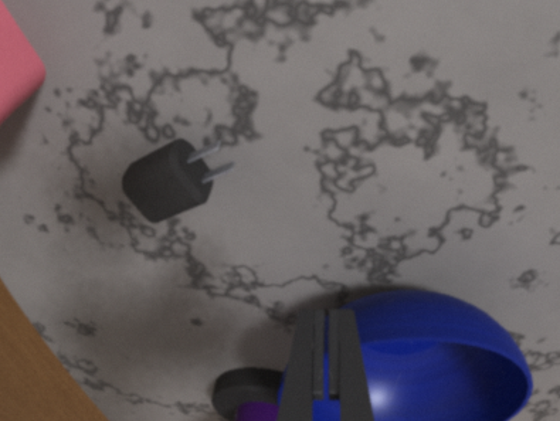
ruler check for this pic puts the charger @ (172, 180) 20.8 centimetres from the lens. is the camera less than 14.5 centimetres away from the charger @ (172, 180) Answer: No
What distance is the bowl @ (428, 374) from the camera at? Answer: 31.2 centimetres
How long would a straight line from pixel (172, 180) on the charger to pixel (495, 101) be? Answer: 15 centimetres
